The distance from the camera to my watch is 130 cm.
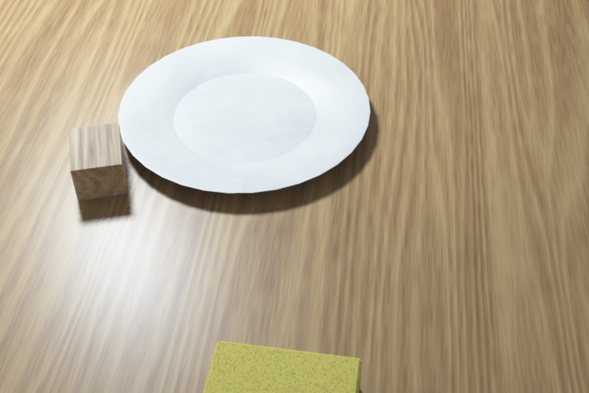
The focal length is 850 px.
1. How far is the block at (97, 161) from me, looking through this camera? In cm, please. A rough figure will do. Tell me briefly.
That's 76 cm.
